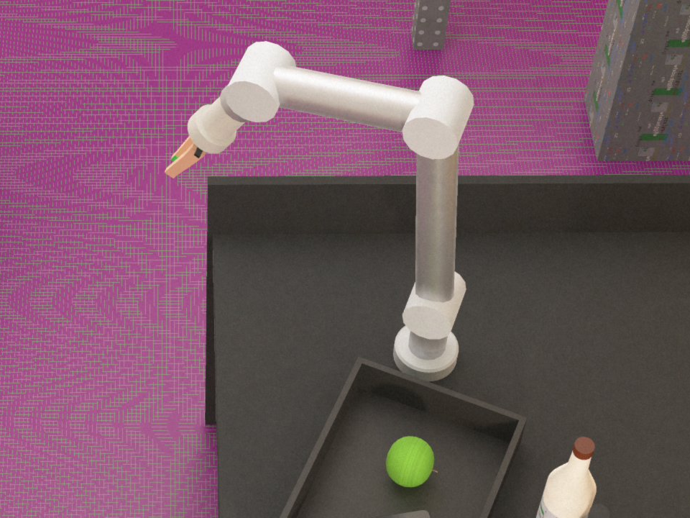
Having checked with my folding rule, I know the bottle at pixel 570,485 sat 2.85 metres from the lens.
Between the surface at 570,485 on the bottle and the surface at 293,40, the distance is 2.21 metres.
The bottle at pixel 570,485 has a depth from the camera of 2.85 metres.
